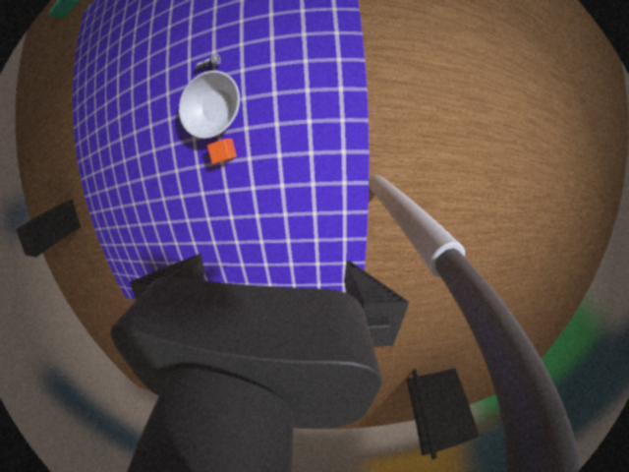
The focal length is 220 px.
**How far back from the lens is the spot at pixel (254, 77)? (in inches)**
Roughly 11.4 inches from the viewpoint.

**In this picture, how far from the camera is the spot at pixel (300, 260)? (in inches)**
It's 17.3 inches away.

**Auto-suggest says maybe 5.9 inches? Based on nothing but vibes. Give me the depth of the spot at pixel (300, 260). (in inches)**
It's roughly 17.3 inches from the lens.

